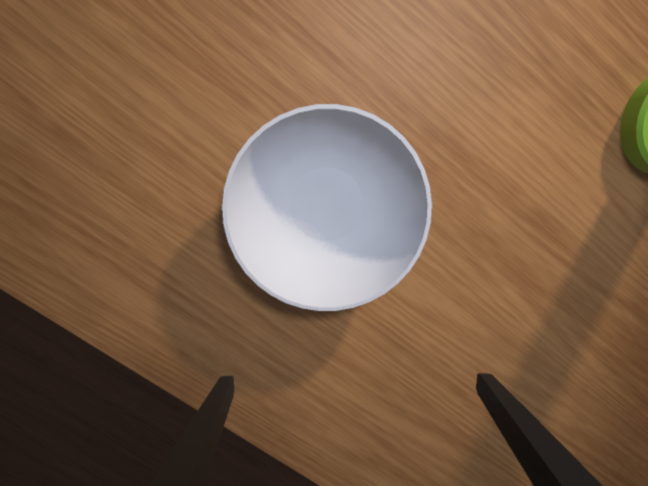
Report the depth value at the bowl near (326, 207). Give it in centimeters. 33
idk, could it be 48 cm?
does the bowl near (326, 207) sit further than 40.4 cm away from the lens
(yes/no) No
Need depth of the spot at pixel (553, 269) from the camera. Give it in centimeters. 35.1
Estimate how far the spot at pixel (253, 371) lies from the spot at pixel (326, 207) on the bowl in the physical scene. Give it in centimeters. 17.6
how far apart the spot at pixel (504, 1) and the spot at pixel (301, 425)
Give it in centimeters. 41.5
